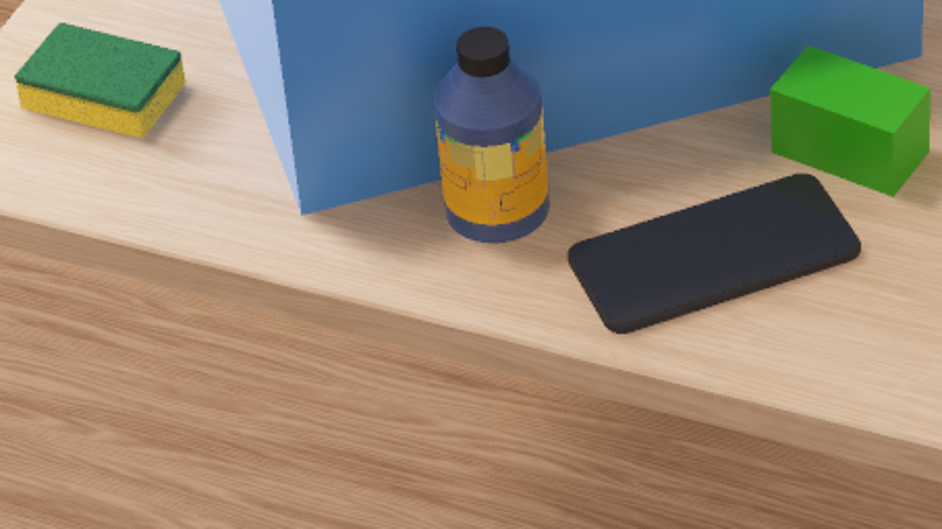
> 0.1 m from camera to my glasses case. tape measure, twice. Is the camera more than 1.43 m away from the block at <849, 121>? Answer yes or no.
yes
